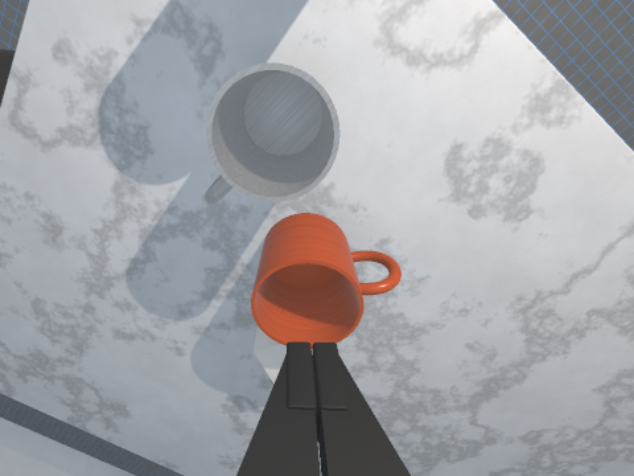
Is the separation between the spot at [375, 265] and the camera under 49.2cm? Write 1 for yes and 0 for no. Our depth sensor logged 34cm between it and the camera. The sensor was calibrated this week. 1
